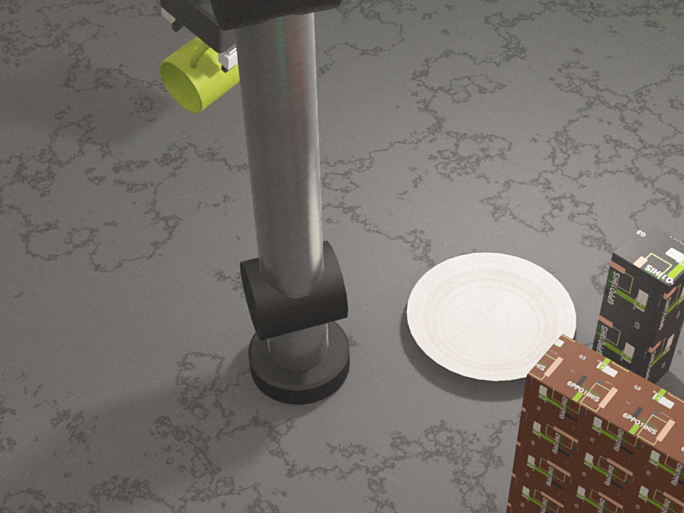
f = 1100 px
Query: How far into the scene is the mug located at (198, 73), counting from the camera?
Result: 56in
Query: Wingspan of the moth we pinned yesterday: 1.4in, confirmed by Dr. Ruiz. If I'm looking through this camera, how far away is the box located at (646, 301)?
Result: 44.4in
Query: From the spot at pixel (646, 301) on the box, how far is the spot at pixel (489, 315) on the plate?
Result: 9.3in
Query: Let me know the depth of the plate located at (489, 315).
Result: 52in
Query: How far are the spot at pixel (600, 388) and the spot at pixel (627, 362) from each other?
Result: 12.3in
